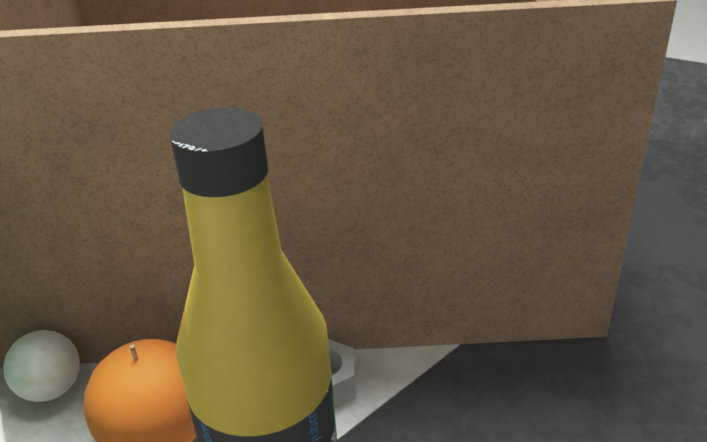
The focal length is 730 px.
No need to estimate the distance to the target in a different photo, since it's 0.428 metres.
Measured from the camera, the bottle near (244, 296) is 0.256 metres away.
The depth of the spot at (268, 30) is 0.352 metres.
